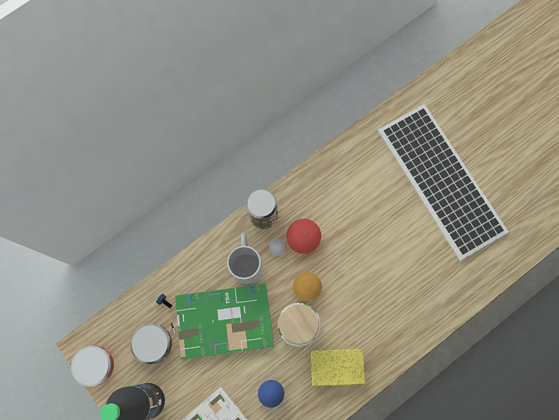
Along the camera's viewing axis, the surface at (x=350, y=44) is 2.13 m out.
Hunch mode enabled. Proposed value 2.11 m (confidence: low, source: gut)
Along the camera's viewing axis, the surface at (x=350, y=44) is 2.13 m out.
